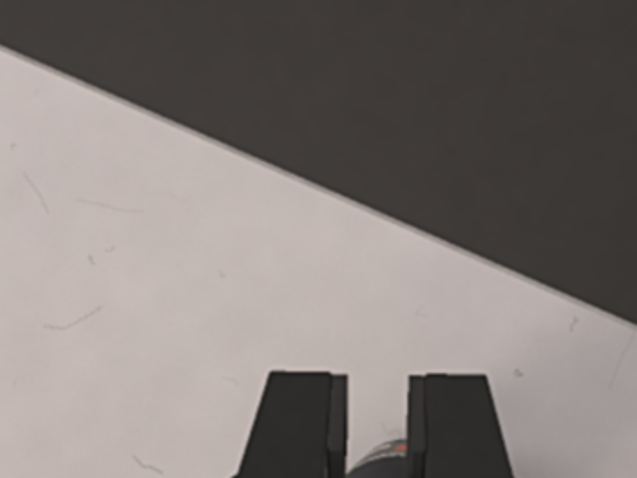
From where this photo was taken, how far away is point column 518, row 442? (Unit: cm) 35 centimeters
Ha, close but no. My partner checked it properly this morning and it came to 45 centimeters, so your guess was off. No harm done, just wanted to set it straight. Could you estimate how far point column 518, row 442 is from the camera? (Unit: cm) 45 centimeters
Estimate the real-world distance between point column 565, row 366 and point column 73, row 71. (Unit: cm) 111 centimeters
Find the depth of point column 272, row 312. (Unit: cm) 47 centimeters
